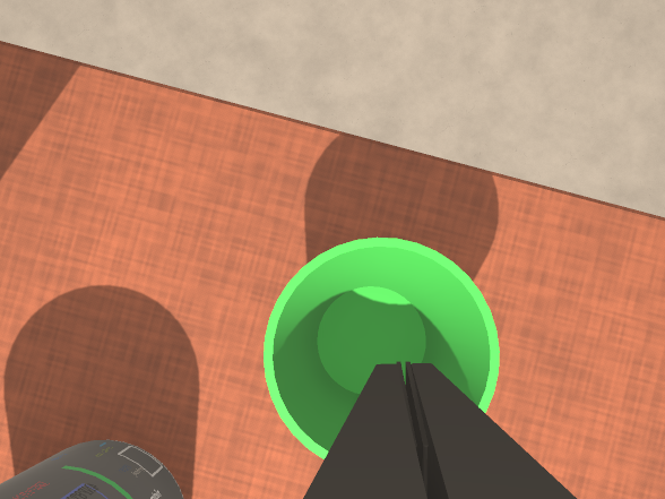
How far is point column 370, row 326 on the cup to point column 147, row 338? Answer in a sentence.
In the real scene, point column 370, row 326 on the cup and point column 147, row 338 are separated by 99mm, point to point.
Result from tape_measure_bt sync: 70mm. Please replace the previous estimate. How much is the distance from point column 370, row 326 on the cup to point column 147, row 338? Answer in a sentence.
The segment joining point column 370, row 326 on the cup and point column 147, row 338 has a length of 70mm.
